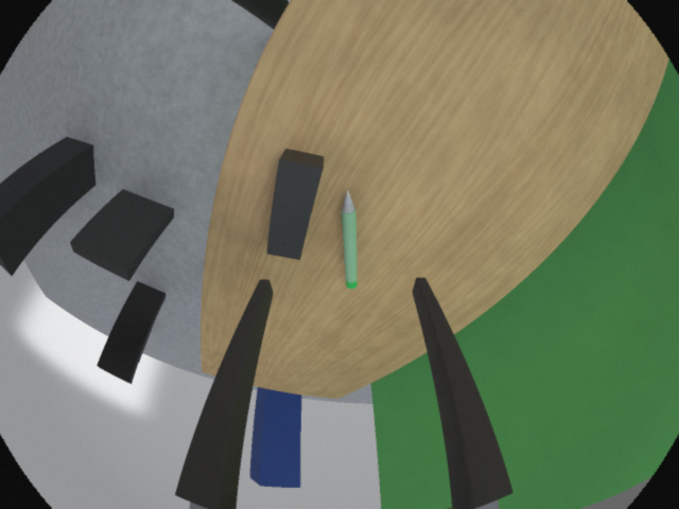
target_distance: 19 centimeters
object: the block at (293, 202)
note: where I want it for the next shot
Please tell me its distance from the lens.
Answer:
20.9 centimeters.
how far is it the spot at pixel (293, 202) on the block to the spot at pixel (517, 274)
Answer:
39 centimeters.
